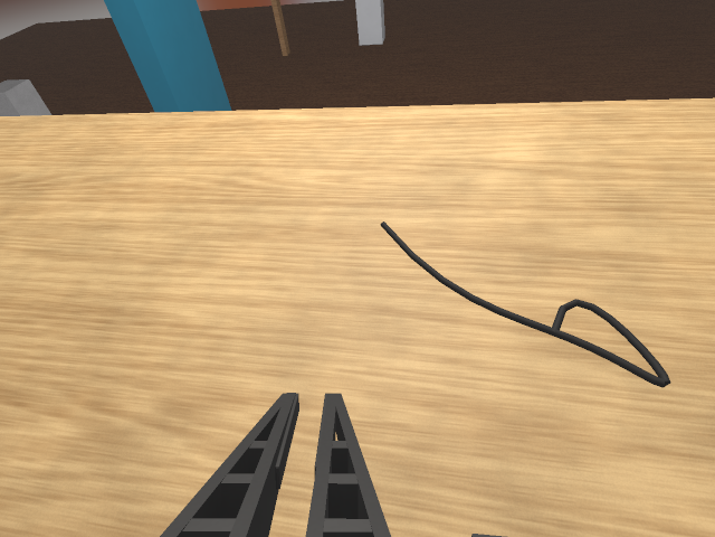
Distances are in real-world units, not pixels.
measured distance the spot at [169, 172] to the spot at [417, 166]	25 centimeters
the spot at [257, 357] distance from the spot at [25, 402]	14 centimeters
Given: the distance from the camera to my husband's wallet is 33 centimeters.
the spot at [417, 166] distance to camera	38 centimeters
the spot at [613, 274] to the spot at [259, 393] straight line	23 centimeters
